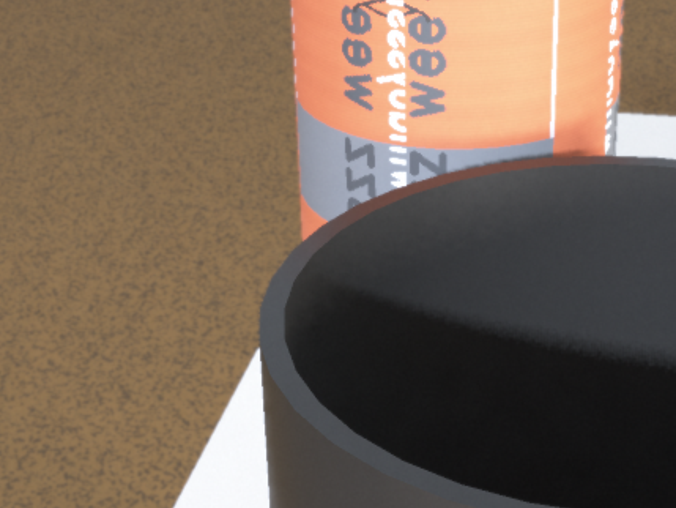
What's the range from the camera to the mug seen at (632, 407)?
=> Looks like 25.5 cm.
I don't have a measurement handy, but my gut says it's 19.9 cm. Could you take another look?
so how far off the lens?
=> 25.5 cm.
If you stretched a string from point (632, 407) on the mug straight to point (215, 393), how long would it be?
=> About 72 cm, straight-line.
